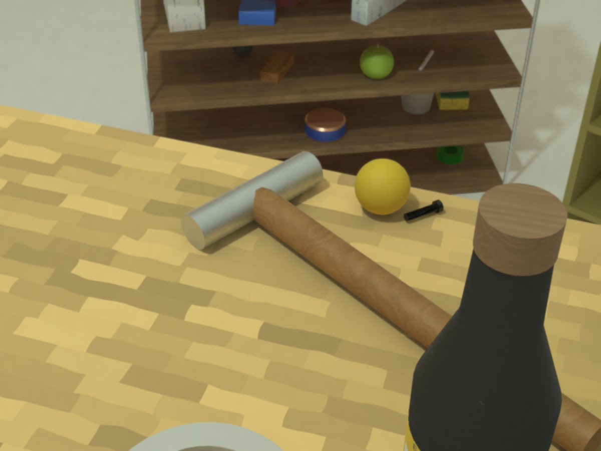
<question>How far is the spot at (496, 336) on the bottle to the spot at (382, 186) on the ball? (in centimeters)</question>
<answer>Measured point to point, the spot at (496, 336) on the bottle and the spot at (382, 186) on the ball are 32.2 cm apart.</answer>
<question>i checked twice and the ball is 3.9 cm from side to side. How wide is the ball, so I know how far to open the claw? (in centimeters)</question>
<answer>Edge to edge, the ball spans 3.9 cm.</answer>
